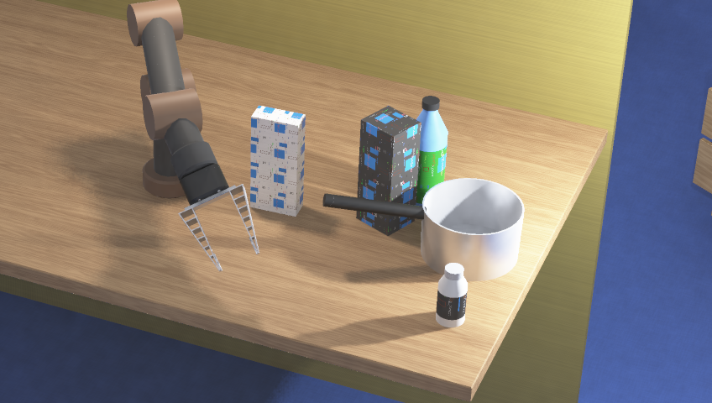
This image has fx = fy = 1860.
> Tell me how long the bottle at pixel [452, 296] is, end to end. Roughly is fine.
About 0.1 meters, I think.
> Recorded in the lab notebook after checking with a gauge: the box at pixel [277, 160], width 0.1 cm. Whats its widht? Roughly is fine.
0.1 cm can't be right. It looks like about 0.1 meters.
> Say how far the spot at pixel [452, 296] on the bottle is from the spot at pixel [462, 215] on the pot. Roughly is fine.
They're about 0.3 meters apart.
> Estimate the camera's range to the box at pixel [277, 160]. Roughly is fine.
It's 3.2 meters away.
